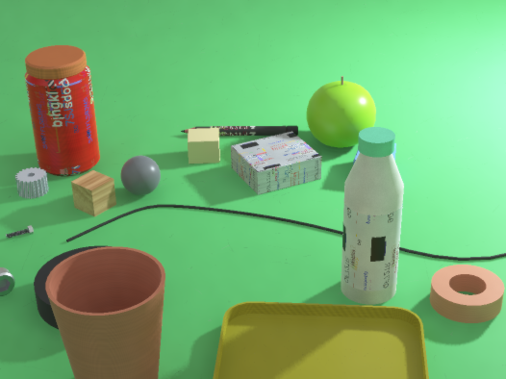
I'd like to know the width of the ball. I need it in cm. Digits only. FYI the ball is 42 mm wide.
4.2
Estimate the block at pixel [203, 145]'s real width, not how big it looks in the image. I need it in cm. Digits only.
3.5
